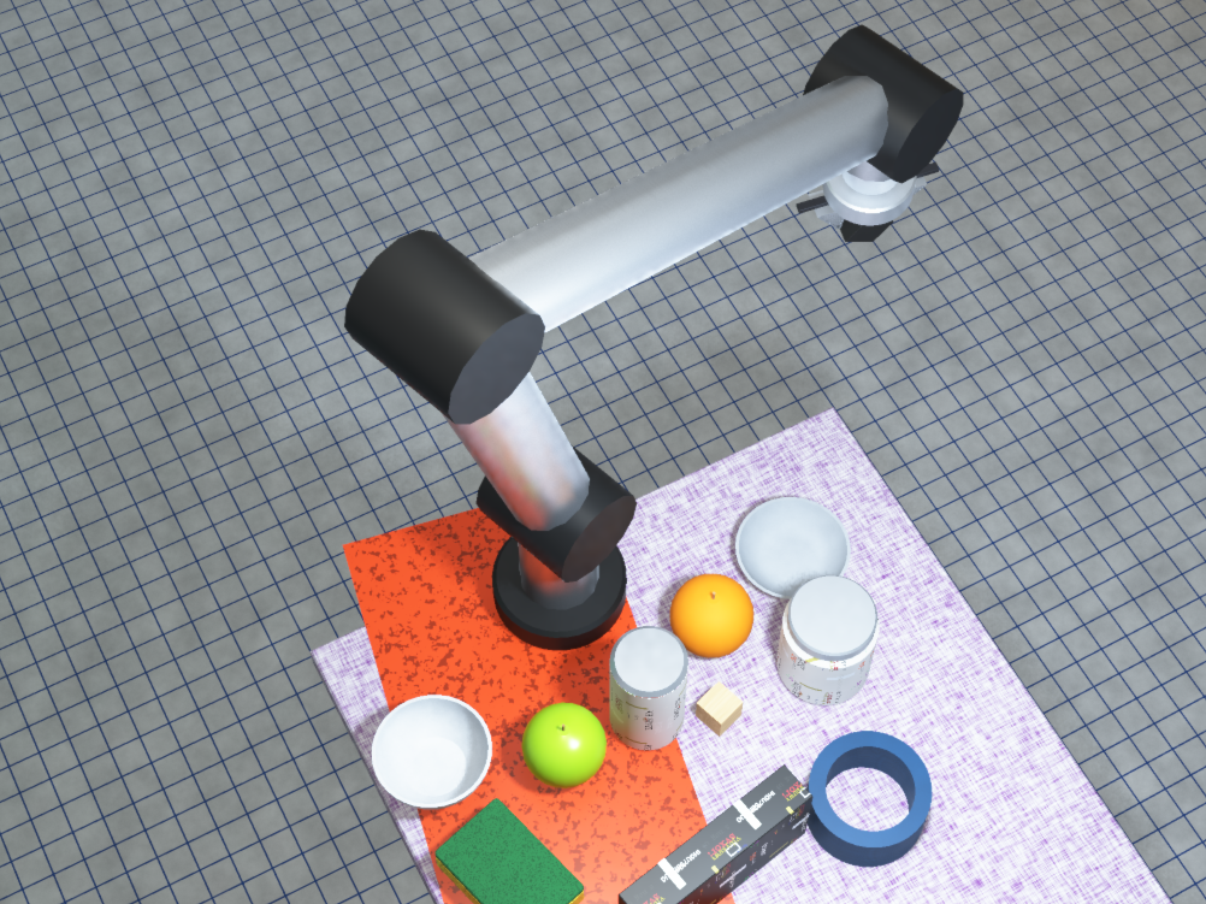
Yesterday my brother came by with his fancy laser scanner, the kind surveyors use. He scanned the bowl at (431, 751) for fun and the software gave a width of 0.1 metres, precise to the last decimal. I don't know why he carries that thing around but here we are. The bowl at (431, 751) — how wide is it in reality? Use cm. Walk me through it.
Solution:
True span ≈ 10.0 cm (from the question)
So the width is 10.0 cm.
